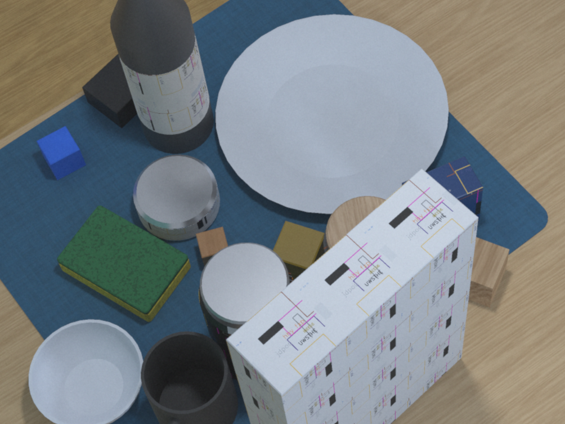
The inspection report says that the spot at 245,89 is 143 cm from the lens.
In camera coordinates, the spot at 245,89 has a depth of 143 cm.
